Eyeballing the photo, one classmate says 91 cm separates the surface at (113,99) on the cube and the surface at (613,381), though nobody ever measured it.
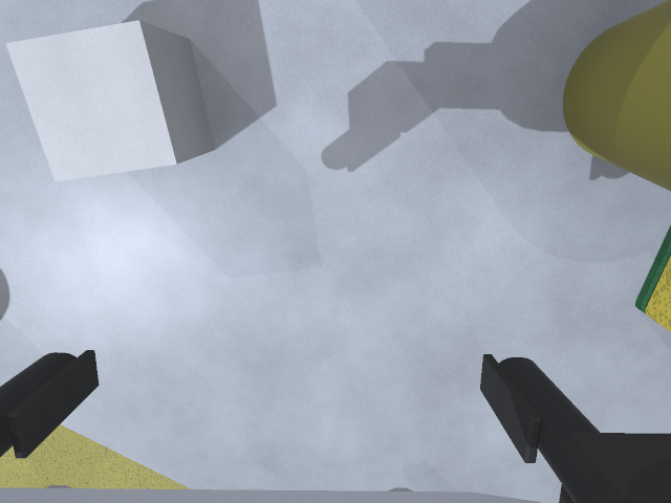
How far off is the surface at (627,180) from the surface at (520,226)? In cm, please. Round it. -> My estimate is 4 cm.
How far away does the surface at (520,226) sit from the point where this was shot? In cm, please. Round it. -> Depth: 18 cm.
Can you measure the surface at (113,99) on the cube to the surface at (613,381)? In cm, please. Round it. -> approx 24 cm
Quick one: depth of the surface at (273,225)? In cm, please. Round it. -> Its depth is about 19 cm.
